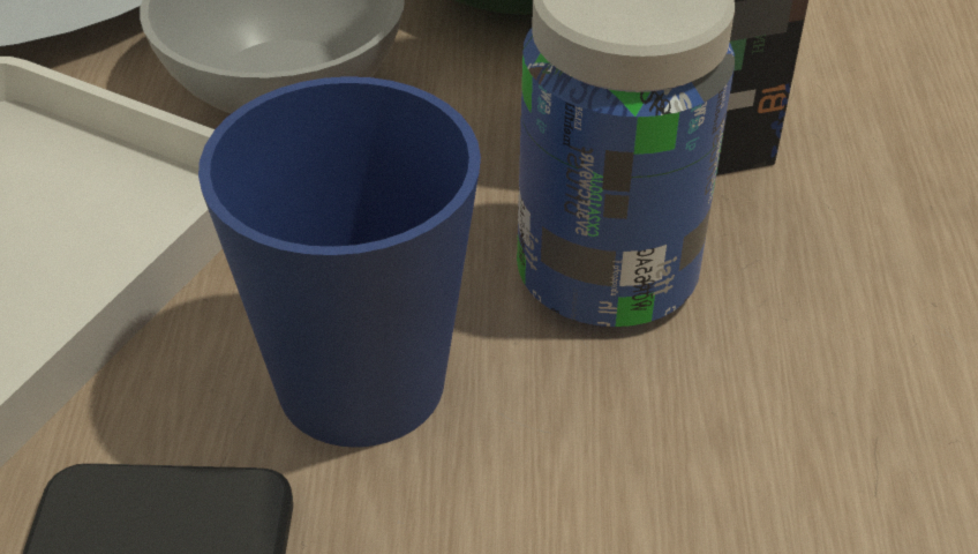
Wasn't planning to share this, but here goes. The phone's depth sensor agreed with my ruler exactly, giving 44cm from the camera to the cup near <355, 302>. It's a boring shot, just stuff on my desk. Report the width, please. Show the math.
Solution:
Distance ~ 44.0 cm (your figure)
Opposite edges: (241, 299), (471, 214)
Span in pixels = sqrt((471 - 241)**2 + (299 - 214)**2) = 245 px
Focal length ~ 1300 px
Physical span = distance * span in pixels / focal length = 44.0 * 245 / 1300 = 8.3 cm
